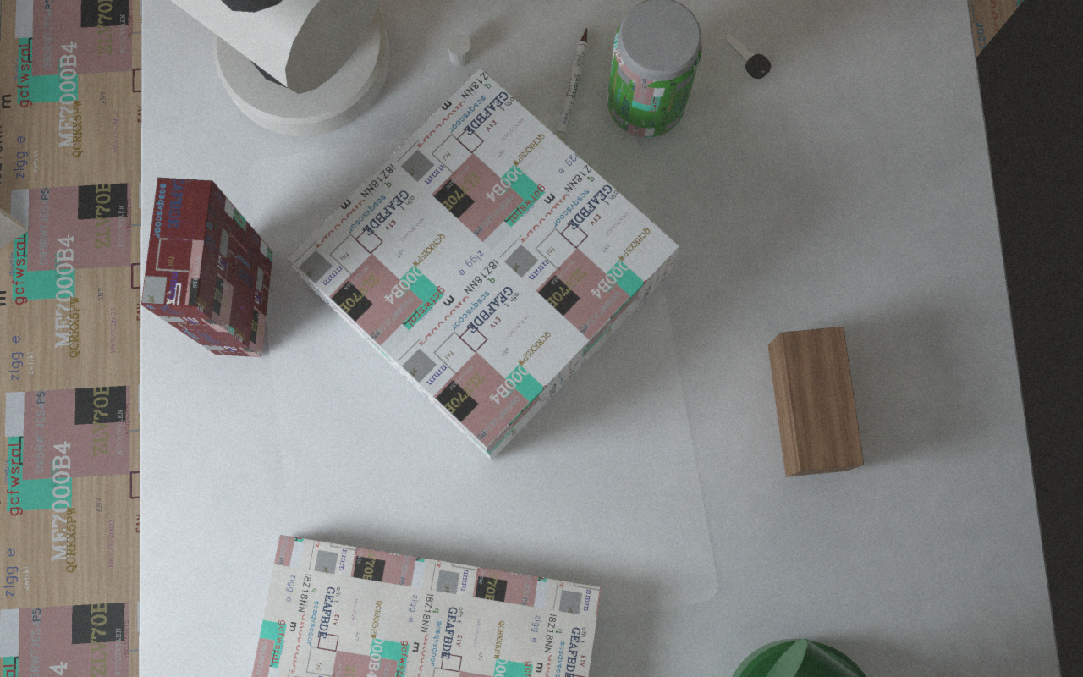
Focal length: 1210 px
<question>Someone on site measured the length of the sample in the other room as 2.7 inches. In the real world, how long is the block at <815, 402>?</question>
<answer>Around 4.2 inches.</answer>
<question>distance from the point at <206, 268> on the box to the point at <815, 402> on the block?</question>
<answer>Around 17.5 inches.</answer>
